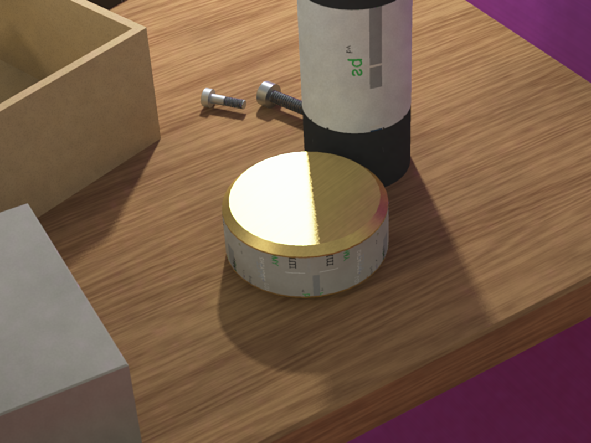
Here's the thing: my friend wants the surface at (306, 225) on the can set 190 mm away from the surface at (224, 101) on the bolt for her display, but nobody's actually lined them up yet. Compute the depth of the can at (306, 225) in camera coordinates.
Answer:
669 mm
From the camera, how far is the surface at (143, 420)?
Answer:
620 mm
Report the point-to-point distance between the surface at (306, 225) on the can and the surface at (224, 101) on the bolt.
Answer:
164 mm
